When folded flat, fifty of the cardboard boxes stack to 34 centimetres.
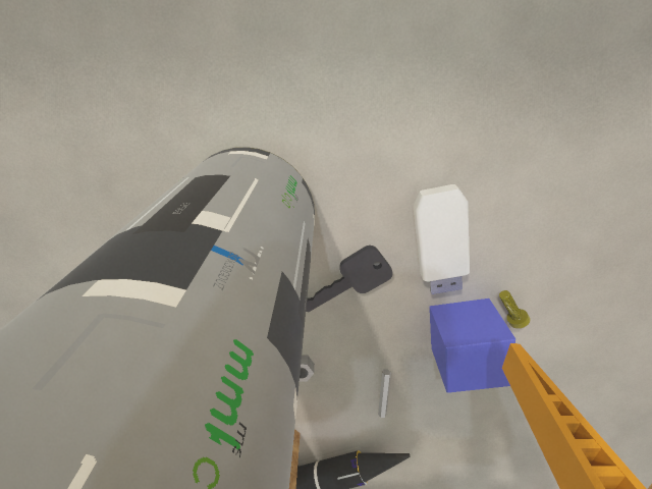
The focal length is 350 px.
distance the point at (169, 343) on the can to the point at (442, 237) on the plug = 12.1 centimetres
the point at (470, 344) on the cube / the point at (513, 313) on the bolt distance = 3.5 centimetres
